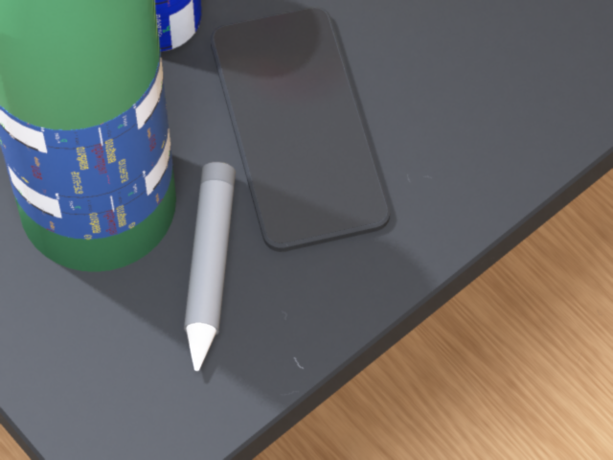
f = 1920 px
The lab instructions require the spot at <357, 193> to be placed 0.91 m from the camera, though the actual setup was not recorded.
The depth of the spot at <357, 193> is 1.07 m.
